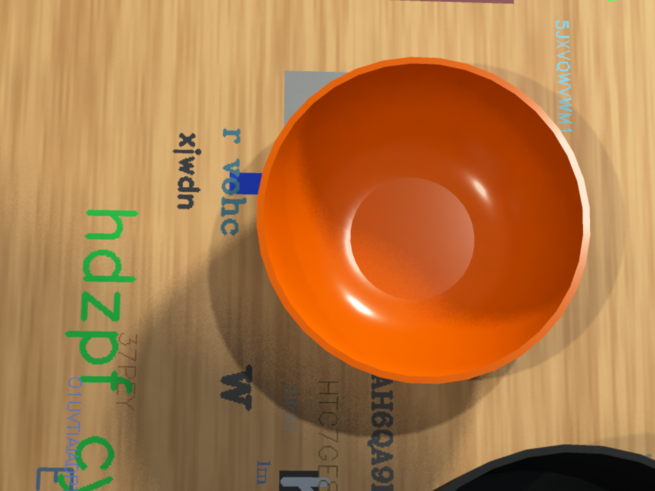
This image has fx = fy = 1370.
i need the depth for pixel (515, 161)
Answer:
617 mm.
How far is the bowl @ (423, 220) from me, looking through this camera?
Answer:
626 mm.
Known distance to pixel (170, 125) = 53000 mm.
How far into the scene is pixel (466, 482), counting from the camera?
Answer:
512 mm.
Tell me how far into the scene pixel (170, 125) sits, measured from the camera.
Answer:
It looks closer to 633 mm, so I'd double-check that 53000 mm.
